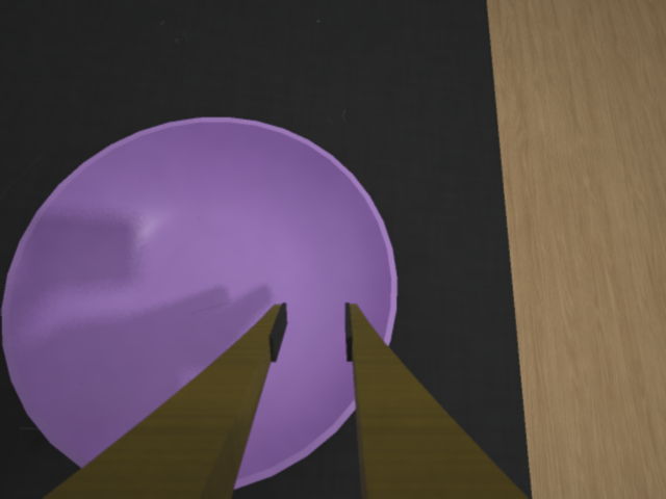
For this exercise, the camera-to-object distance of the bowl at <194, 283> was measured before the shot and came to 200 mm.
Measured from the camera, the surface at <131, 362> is 179 mm away.
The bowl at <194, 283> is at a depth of 200 mm.
